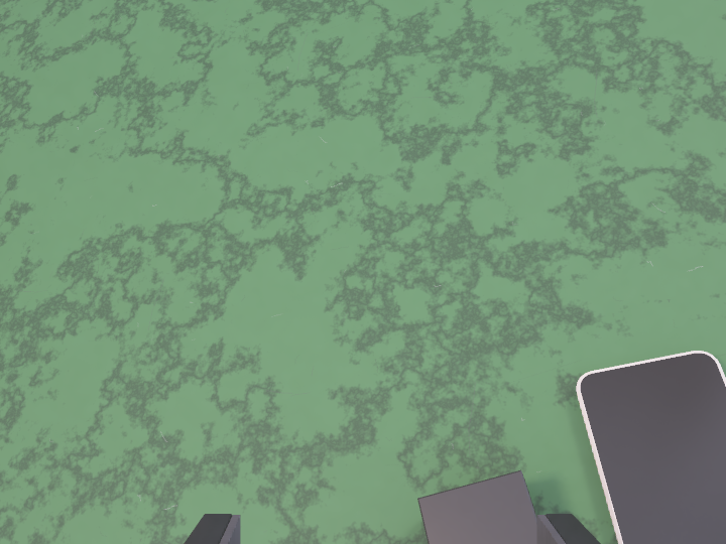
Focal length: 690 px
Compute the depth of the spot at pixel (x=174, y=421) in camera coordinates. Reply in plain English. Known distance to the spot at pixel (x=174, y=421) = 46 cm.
The camera is 46 cm from the spot at pixel (x=174, y=421).
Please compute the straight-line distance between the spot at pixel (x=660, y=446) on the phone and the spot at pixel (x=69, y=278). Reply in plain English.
43.9 cm
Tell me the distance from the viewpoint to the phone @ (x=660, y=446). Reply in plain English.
The depth is 36.2 cm.
